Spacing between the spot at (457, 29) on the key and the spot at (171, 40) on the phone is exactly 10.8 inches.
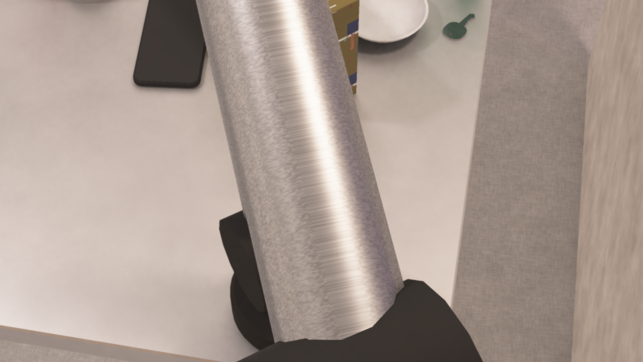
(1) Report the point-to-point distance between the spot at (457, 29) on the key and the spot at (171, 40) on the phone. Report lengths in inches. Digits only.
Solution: 10.8
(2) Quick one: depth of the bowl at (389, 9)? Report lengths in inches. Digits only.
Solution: 43.2
